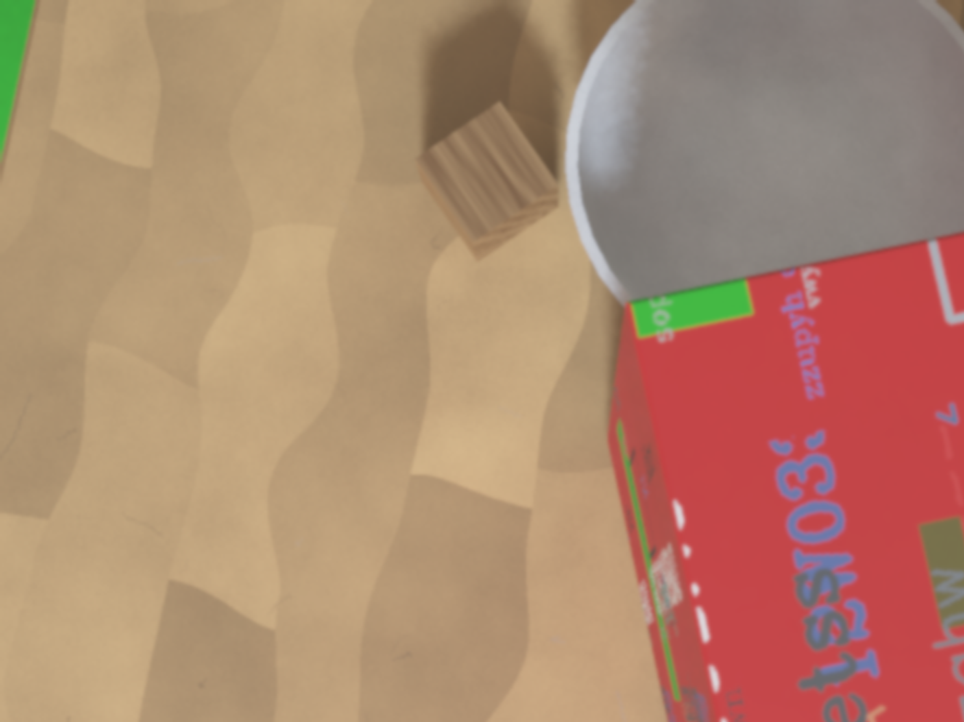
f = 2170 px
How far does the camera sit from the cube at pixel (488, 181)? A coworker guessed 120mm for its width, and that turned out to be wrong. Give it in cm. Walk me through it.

True size ≈ 2.8 cm
Edges: (444, 211), (532, 151)
Size in pixels = √((532 − 444)² + (211 − 151)²) = 107 px
Distance = focal length × true size ÷ size in pixels = 2170 × 2.8 ÷ 107 = 56.8 cm
